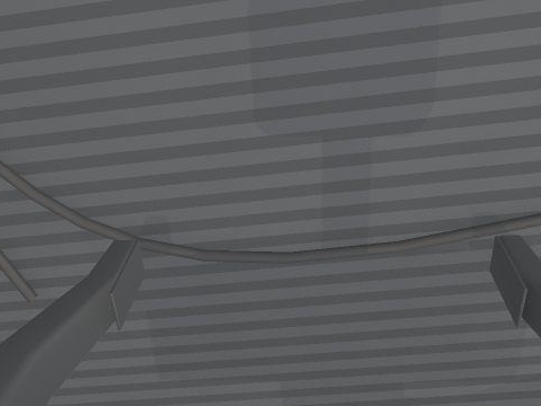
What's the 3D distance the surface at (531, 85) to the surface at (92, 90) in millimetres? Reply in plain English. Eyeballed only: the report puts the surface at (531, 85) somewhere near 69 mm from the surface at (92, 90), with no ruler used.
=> 146 mm or so.
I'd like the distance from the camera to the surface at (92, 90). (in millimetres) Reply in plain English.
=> 193 mm.
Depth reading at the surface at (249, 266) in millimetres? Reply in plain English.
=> It's about 222 mm away.
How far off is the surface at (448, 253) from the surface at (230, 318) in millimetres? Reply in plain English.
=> It's about 93 mm.
